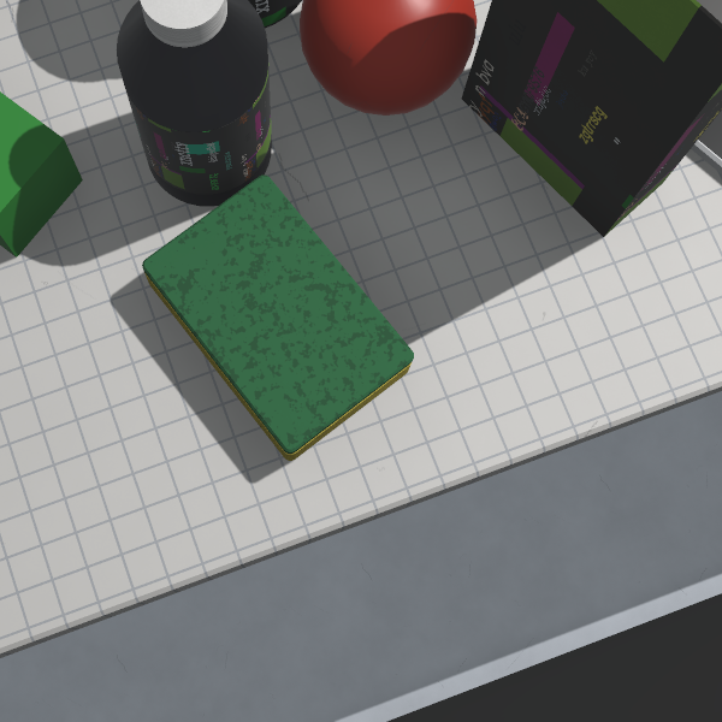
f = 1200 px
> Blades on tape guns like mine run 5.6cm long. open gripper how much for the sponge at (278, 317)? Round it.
7cm.
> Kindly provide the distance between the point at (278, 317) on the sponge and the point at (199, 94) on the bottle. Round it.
10cm.
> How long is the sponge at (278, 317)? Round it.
10cm.
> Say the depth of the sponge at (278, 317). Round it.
50cm.
